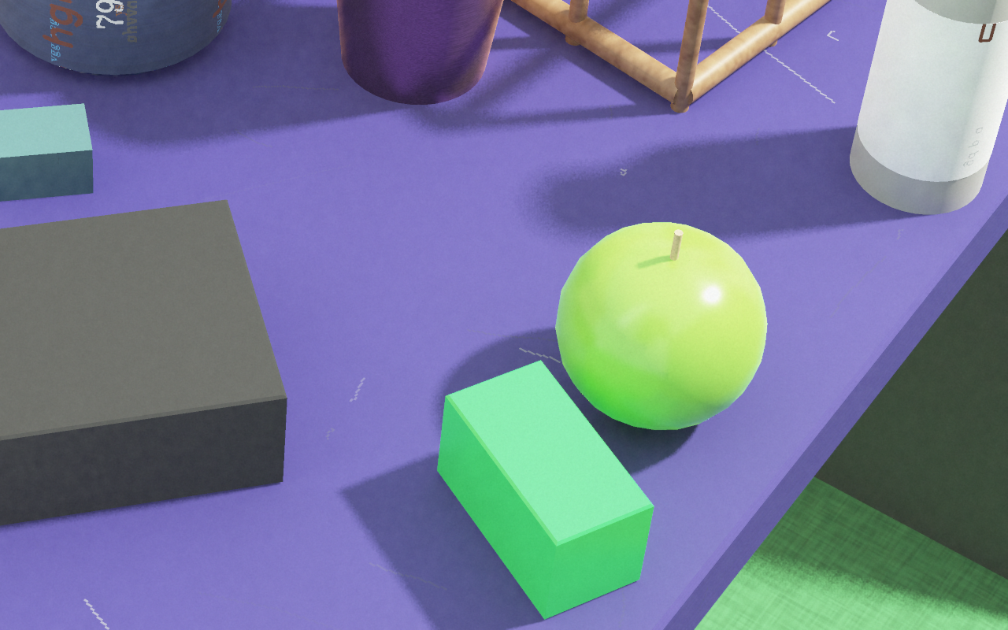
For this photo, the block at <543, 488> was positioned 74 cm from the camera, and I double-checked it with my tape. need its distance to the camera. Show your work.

Distance ≈ 74.0 cm (from the question)
No estimate is needed, so the answer is 74.0 cm.
